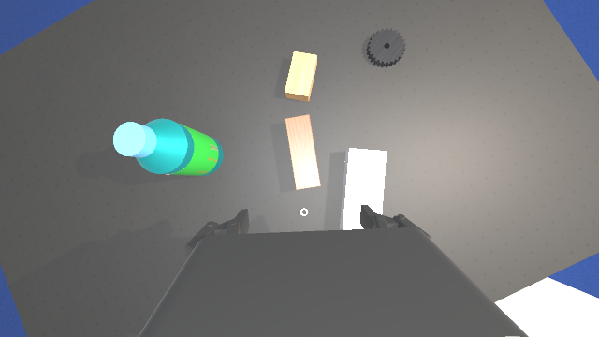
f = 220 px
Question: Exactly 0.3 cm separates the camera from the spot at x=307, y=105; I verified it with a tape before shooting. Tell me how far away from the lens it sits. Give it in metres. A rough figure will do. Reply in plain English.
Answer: I think there's been a mix-up: it looks like 0.3 m, not 0.3 cm.

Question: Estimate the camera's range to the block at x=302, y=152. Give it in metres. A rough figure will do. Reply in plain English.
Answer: I'd estimate 0.27 m.

